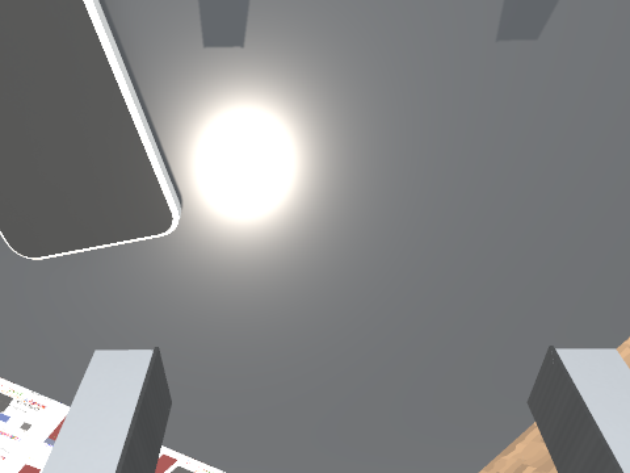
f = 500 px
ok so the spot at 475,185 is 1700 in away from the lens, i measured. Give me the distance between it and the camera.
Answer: That 1700 in doesn't fit this picture. I'd estimate 7.8 in.
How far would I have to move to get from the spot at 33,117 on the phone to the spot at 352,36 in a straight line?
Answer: 4.4 in
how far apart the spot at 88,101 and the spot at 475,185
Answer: 5.7 in
